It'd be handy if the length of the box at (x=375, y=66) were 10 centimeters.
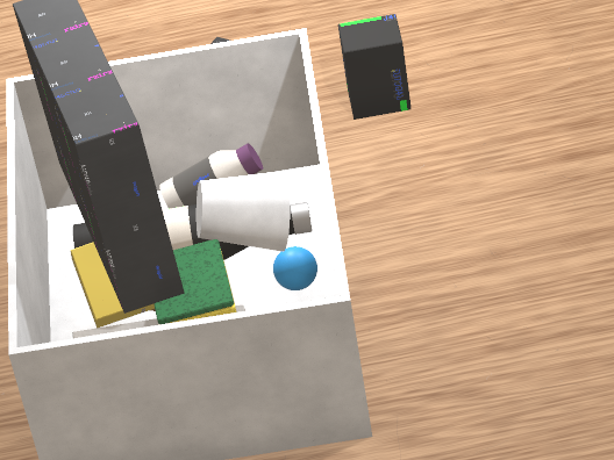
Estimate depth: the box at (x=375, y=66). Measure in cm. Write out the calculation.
Actual size ≈ 10.1 cm
Opposite edges: (368, 19), (382, 114)
Size in the image = sqrt((382 - 368)^2 + (114 - 19)^2) = 96 px
Focal length ≈ 2490 px
Depth = focal length * actual size / size in the image = 2490 * 10.1 / 96 = 262.0 cm
